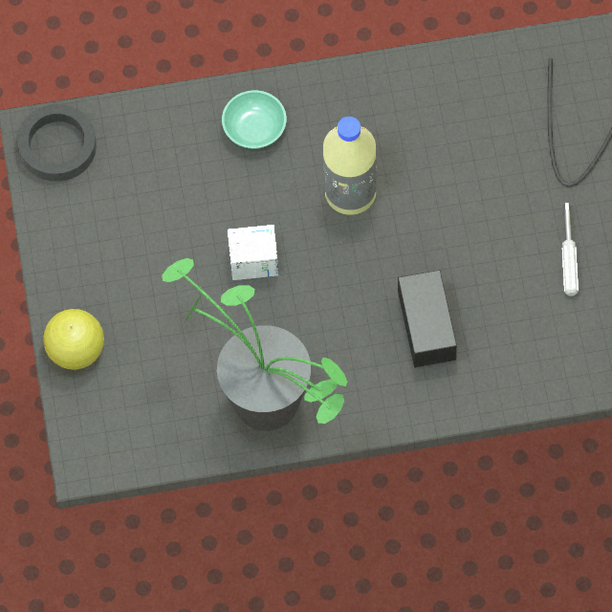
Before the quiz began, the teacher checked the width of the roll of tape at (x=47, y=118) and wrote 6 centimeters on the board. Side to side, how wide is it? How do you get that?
True span ~ 6.0 cm (given)
Answer: 6.0 cm
